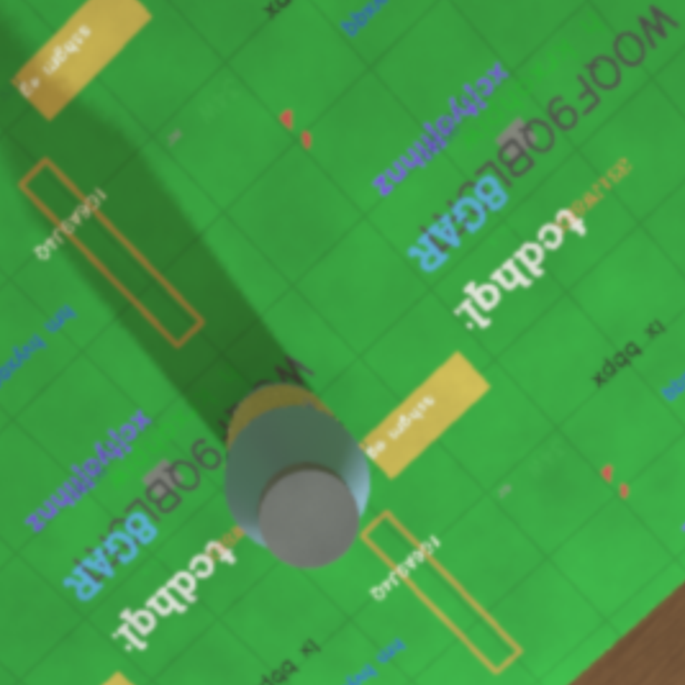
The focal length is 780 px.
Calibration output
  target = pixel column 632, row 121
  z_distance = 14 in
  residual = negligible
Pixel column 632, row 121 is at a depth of 14 in.
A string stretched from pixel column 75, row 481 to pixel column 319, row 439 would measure 6.1 in.
